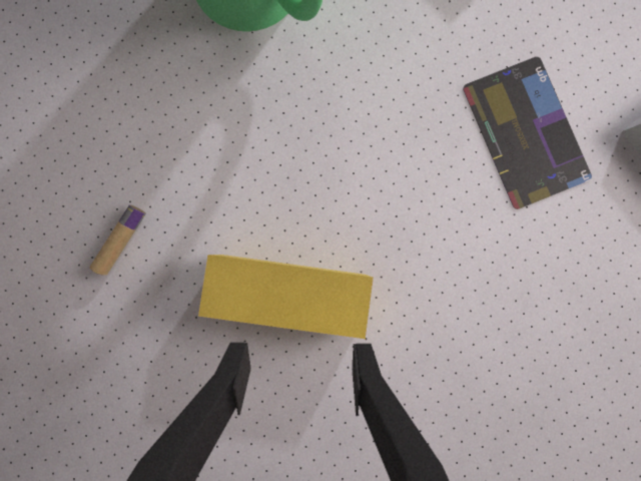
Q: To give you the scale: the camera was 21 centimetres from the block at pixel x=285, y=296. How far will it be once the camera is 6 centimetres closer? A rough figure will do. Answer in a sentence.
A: Going by the figure you gave, it's 15 centimetres.
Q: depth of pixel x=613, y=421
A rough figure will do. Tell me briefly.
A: 24 centimetres from the camera.
